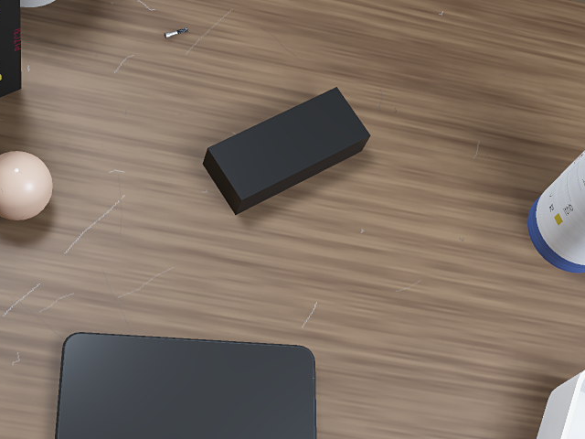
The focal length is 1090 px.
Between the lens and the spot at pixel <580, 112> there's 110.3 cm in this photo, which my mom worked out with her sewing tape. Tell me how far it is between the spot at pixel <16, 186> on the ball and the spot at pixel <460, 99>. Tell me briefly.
44.4 cm
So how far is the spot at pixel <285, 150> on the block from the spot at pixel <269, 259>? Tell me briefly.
I get 9.8 cm.
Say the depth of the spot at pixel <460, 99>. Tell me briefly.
Depth: 107.8 cm.
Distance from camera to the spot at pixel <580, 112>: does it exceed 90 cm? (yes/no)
yes
